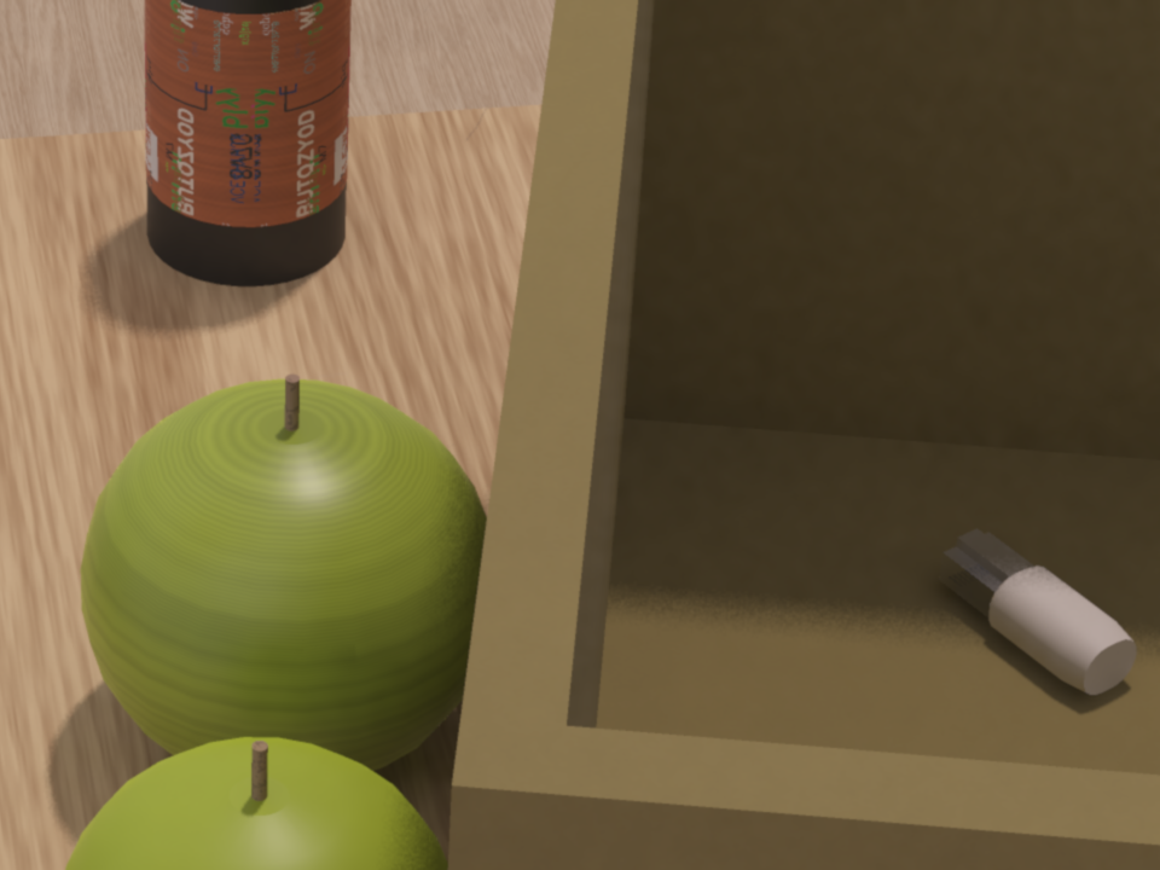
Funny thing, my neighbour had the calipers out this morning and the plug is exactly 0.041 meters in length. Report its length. 0.041 meters.
